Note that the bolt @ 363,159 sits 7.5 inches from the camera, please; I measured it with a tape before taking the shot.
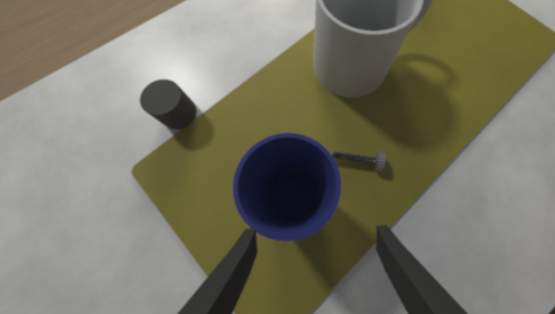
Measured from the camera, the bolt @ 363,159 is 7.5 inches away.
